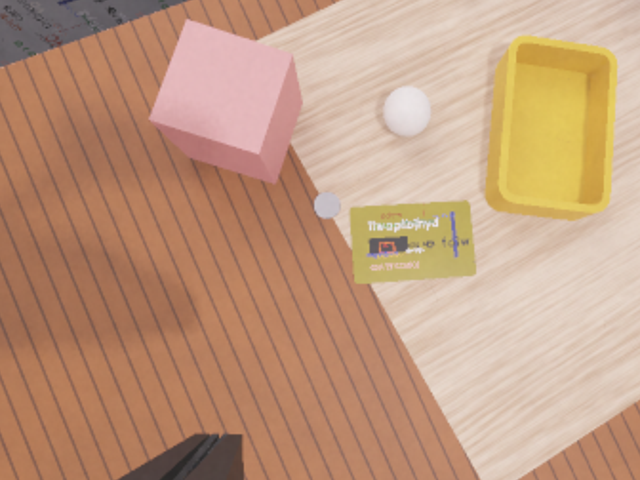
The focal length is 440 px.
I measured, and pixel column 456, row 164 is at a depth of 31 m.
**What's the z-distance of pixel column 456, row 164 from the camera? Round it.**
31 m can't be right. It looks like about 31 cm.

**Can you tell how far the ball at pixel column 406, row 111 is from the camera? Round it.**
Approx. 28 cm.

